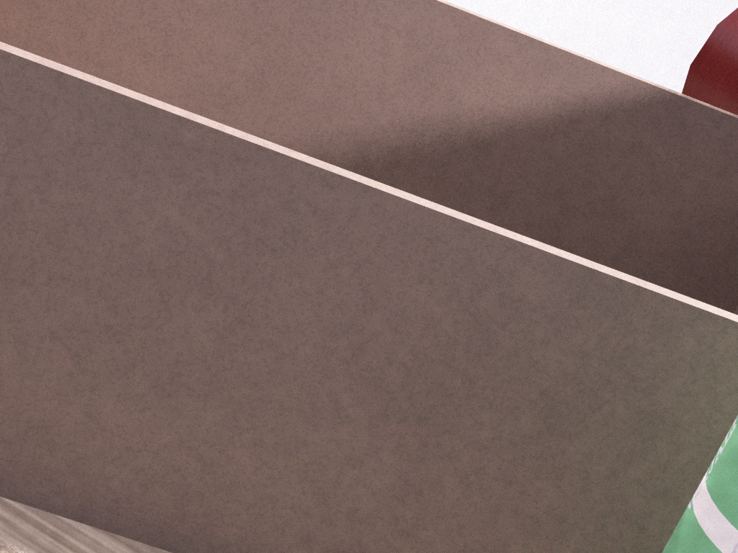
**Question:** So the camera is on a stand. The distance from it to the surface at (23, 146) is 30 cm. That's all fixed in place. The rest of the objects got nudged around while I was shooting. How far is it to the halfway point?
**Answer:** 15 cm

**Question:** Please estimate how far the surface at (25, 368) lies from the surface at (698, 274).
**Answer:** 28.2 cm

